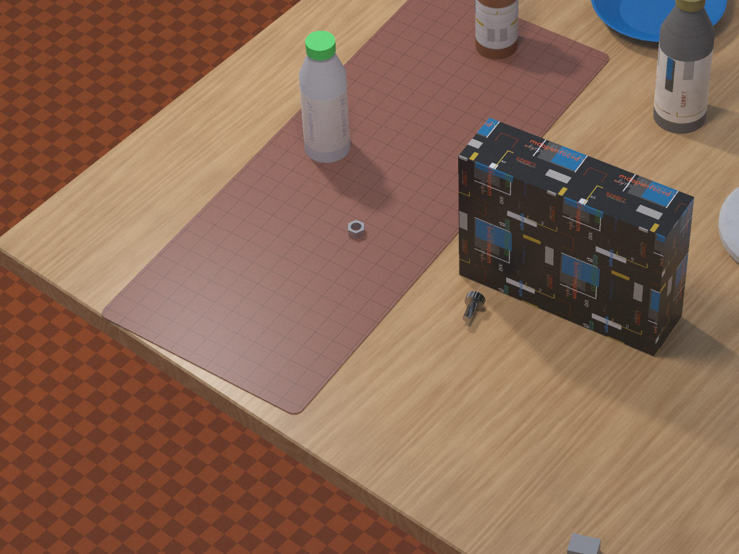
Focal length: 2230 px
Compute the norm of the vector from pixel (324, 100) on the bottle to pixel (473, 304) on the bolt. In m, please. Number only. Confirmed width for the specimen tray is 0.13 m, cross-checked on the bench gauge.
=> 0.3
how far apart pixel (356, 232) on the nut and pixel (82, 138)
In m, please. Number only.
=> 1.6
